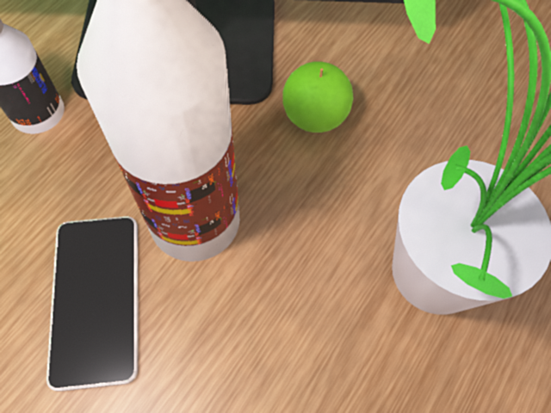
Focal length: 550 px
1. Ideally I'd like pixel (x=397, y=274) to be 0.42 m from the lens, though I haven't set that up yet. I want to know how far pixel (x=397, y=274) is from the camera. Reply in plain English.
Relative to the camera, pixel (x=397, y=274) sits at a depth of 0.489 m.
